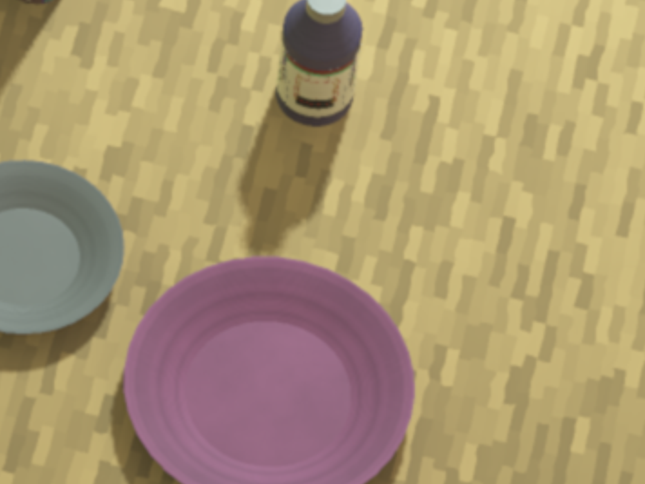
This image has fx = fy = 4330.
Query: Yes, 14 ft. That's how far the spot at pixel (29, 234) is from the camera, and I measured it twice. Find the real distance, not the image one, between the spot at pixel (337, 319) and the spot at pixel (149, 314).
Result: 0.6 ft
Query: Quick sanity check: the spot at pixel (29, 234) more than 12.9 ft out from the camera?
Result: yes
